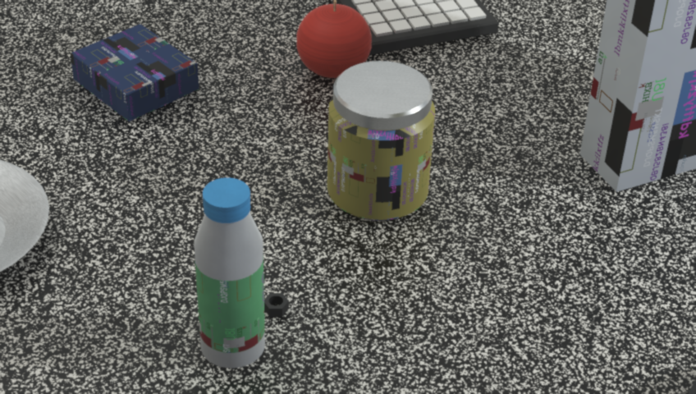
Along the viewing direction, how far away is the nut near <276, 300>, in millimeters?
Depth: 938 mm.
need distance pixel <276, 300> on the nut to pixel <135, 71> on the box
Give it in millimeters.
Around 287 mm.
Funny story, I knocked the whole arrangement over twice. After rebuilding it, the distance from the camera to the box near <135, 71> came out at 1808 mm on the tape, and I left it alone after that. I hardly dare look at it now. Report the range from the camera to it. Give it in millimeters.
The depth is 1808 mm.
